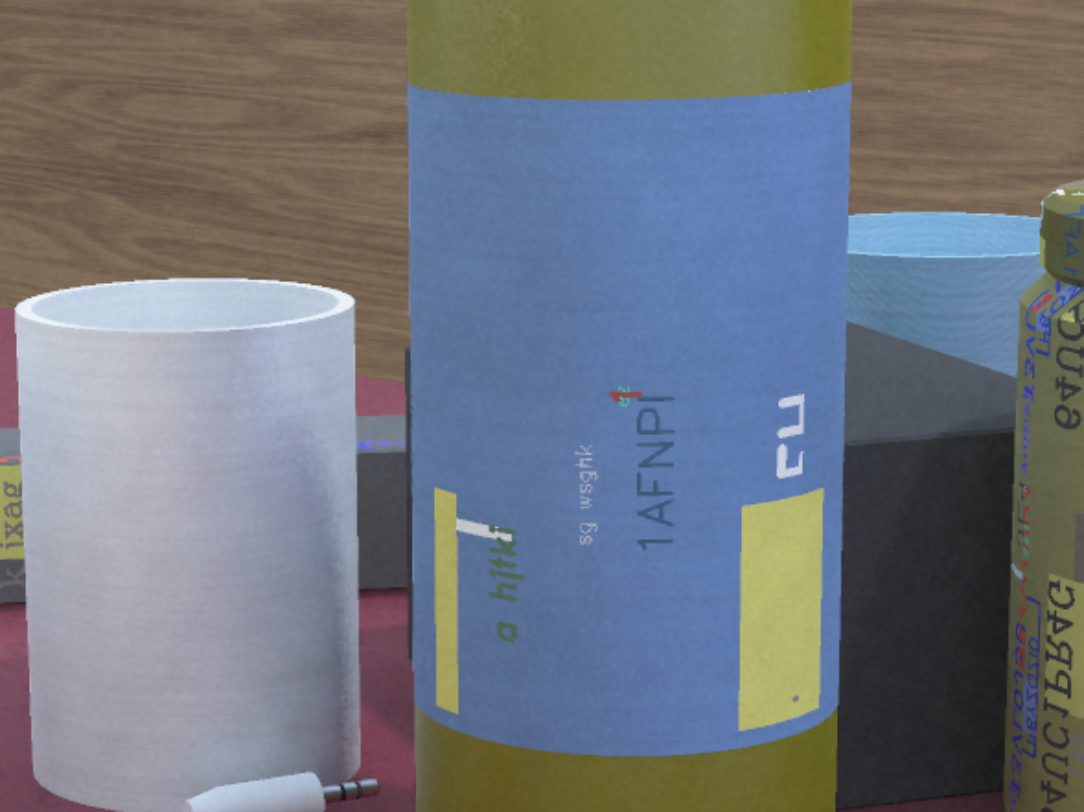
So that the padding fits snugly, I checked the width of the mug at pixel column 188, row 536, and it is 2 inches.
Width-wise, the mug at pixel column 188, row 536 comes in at 2 inches.
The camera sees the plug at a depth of 18 inches.
